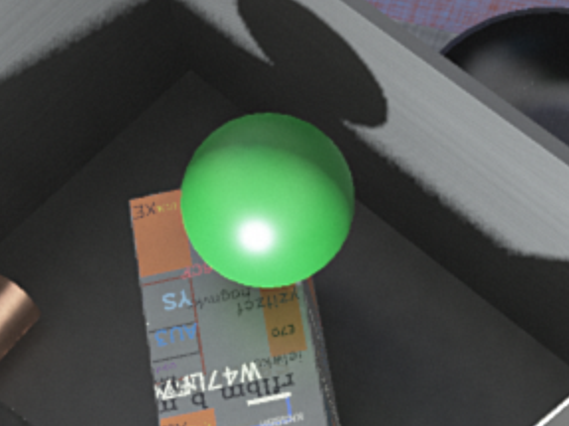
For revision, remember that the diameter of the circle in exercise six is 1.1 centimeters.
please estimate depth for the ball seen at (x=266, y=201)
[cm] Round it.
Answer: roughly 77 centimeters
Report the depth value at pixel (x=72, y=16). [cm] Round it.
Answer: roughly 89 centimeters
